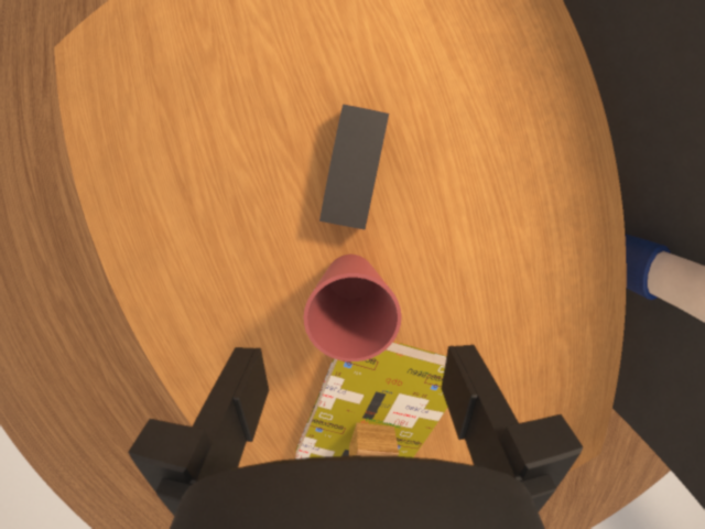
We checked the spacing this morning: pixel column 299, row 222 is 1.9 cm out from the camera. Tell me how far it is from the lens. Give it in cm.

About 32.6 cm, going by the photo. Is 1.9 cm a typo?

